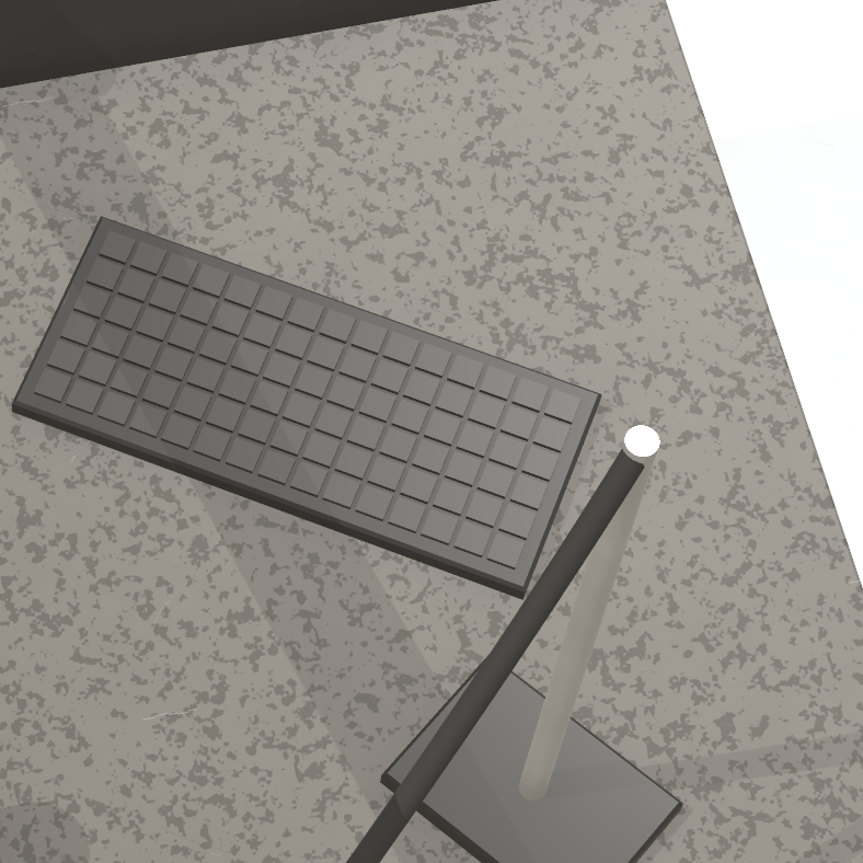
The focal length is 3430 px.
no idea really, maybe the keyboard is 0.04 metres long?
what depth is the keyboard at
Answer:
1.89 metres
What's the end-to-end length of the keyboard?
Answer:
0.3 metres
